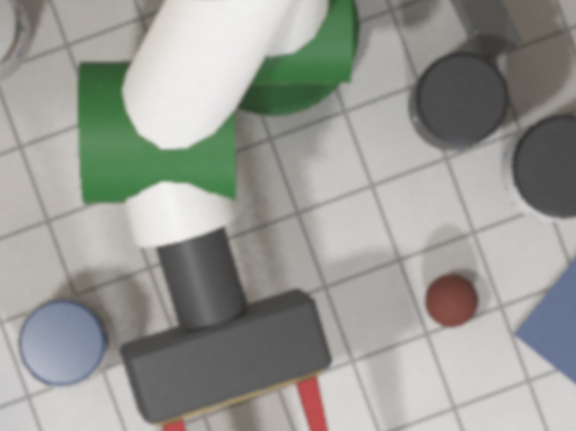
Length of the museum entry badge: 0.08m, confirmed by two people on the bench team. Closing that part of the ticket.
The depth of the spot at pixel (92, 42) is 2.49m.
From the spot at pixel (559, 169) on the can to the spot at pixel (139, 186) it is 0.31m.
